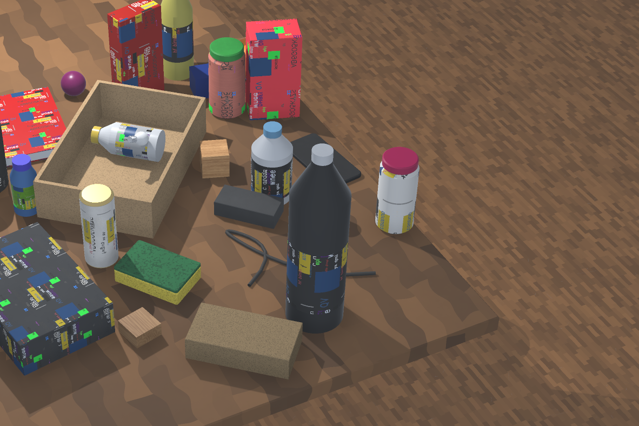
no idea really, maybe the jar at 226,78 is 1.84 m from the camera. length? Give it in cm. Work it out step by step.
Depth ≈ 240.9 cm
Endpoints: (226, 37), (226, 118)
Size in pixels = 118 - 37 = 81 px
Focal length ≈ 1360 px
True size = depth · size in pixels / focal length = 240.9 · 81 / 1360 = 14.3 cm
